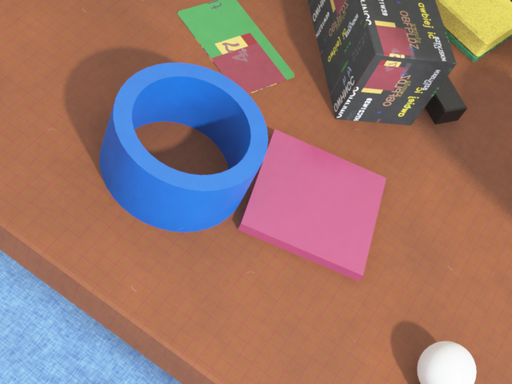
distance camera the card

681 mm

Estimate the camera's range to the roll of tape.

611 mm

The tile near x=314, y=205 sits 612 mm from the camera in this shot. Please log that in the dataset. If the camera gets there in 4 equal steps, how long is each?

153 mm

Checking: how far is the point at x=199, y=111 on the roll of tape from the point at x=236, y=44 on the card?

93 mm

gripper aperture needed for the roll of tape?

94 mm

